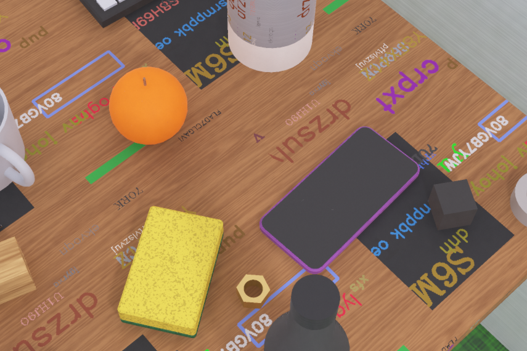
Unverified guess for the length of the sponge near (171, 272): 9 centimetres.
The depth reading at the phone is 85 centimetres.
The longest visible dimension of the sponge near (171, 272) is 11 centimetres.
